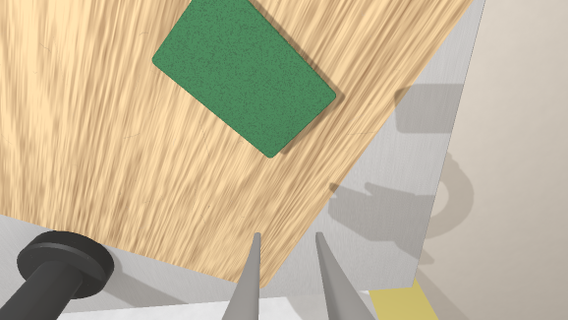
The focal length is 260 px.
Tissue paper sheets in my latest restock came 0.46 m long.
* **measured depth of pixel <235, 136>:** 0.23 m
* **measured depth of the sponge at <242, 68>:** 0.18 m
